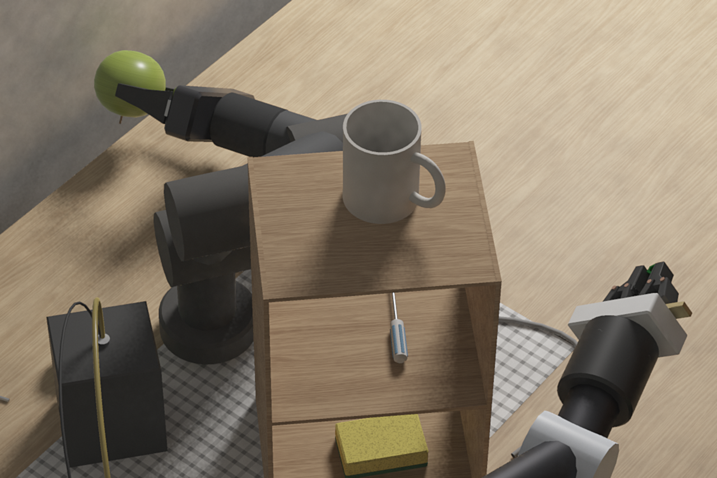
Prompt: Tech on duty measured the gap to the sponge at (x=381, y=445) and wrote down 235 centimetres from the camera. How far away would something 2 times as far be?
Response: 470 centimetres

